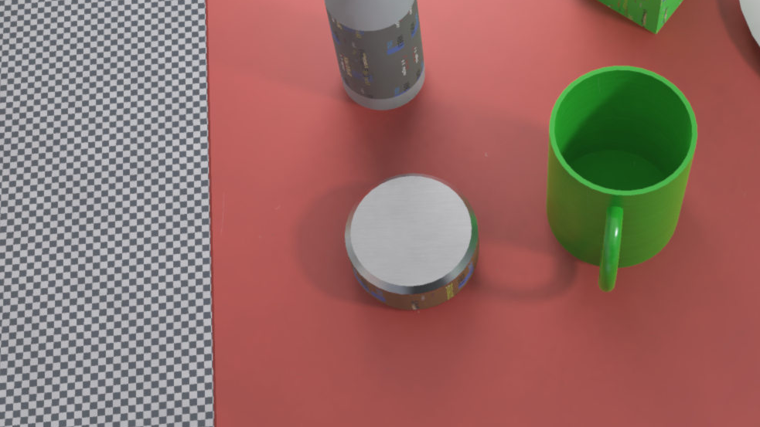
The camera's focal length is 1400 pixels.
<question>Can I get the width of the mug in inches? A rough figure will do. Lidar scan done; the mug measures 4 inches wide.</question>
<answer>4</answer>
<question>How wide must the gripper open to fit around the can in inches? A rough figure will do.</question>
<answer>4</answer>
